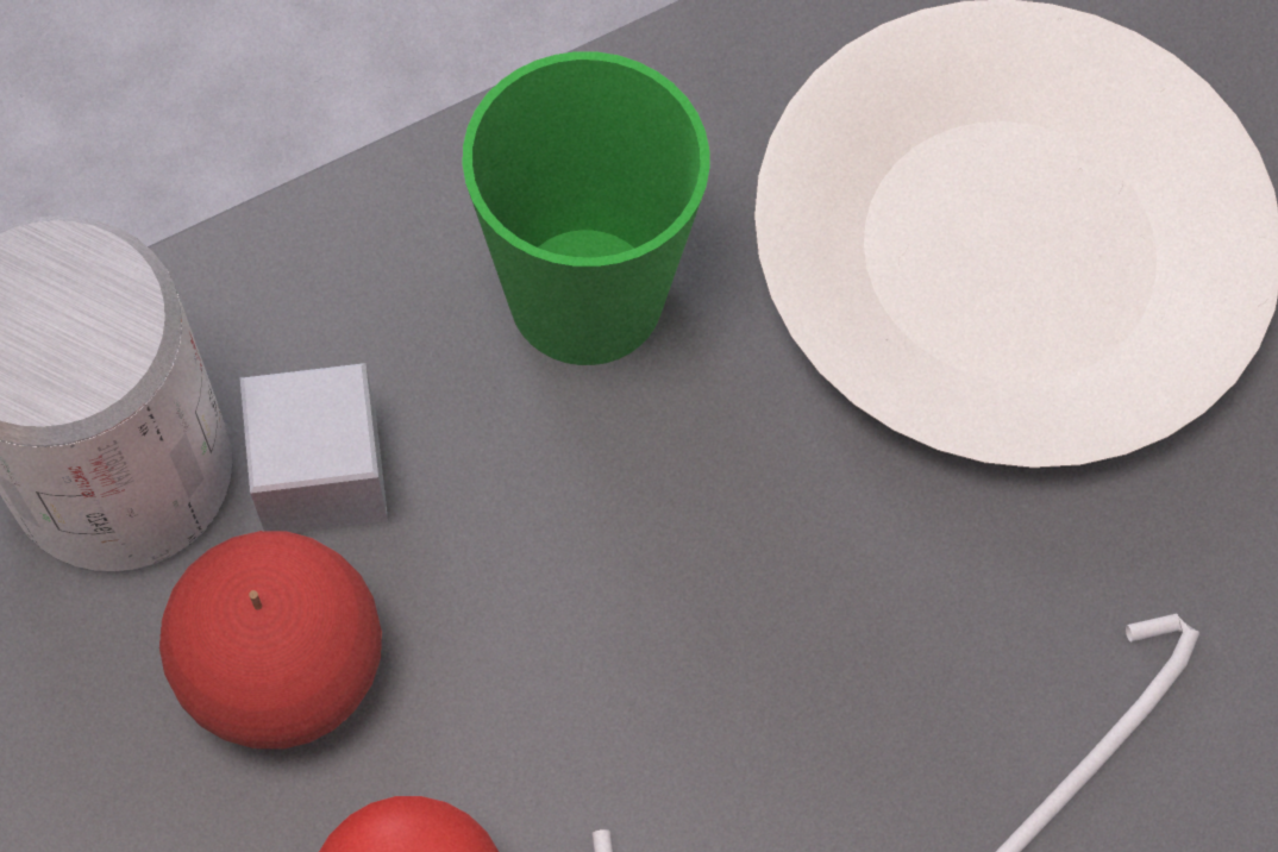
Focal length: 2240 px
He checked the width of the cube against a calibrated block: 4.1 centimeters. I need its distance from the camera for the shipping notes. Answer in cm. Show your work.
Real size ≈ 4.1 cm (from the question)
Endpoints: (248, 457), (378, 442)
Size in pixels = √((378 − 248)² + (457 − 442)²) = 131 px
Distance from the camera = focal length × real size ÷ size in pixels = 2240 × 4.1 ÷ 131 = 70.1 cm
